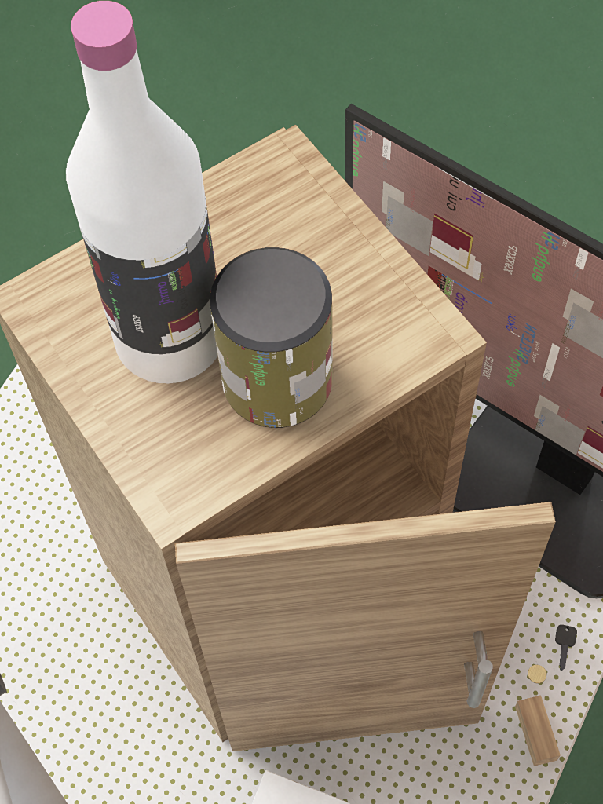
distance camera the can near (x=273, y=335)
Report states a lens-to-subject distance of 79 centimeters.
79 centimeters

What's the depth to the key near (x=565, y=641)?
134.5 centimeters

